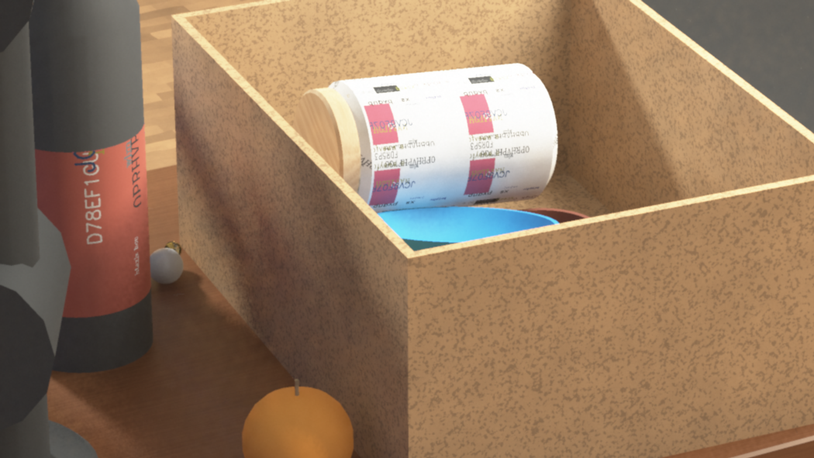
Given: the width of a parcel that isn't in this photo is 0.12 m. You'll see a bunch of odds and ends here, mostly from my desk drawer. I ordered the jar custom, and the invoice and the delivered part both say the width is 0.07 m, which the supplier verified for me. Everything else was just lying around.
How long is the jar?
0.13 m
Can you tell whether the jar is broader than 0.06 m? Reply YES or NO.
YES
